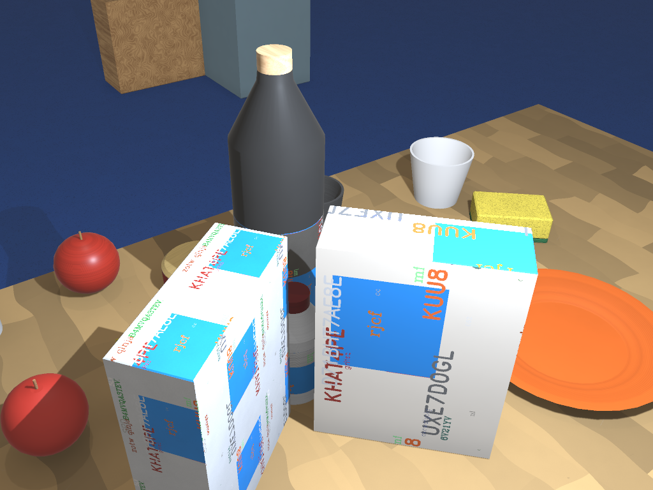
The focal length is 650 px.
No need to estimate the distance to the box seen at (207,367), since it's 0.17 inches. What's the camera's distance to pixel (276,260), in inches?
approx. 19.3 inches
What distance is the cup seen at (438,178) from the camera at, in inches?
approx. 35.1 inches
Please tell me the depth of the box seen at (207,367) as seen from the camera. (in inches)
That 0.17 inches doesn't fit this picture. I'd estimate 15.6 inches.
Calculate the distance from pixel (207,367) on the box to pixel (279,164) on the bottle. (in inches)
approx. 8.5 inches
